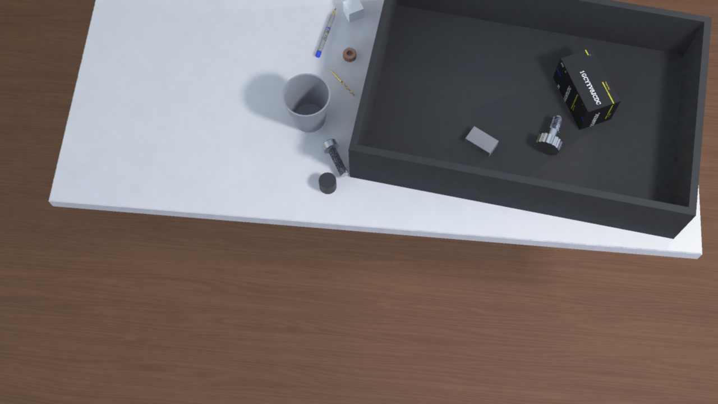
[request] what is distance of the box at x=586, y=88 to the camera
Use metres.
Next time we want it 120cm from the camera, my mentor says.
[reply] 1.65 meters
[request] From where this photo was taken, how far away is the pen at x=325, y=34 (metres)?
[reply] 1.78 meters
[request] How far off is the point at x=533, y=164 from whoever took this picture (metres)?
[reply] 1.68 meters
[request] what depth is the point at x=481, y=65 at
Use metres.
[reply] 1.76 meters
